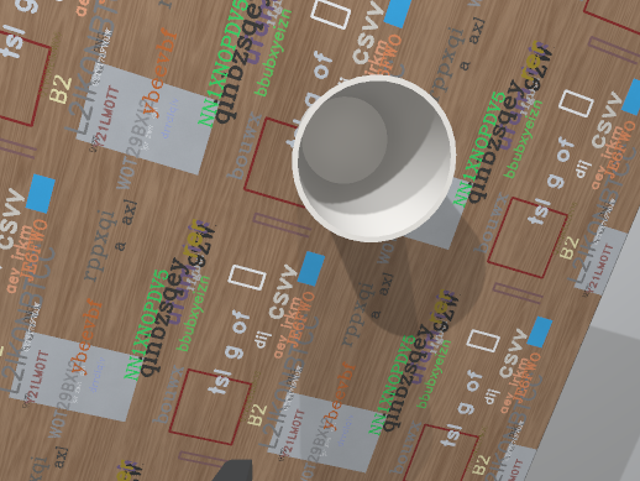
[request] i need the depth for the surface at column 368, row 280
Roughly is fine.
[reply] Somewhere near 0.5 meters.
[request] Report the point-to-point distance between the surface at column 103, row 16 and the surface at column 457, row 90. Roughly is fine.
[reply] Roughly 0.22 meters.
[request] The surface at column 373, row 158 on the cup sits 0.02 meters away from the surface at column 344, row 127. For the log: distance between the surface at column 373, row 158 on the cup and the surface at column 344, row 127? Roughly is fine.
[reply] That's given as 0.02 meters.
